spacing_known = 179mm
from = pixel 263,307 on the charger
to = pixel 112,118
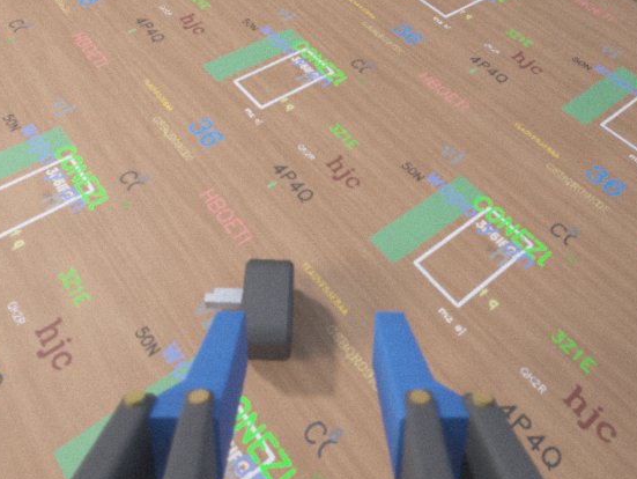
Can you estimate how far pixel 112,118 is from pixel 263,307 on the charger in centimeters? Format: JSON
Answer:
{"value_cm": 17.9}
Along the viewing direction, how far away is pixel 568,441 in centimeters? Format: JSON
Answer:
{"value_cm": 21.6}
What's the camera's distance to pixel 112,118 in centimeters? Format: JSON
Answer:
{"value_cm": 30.7}
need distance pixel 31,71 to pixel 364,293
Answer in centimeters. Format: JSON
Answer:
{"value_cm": 27.1}
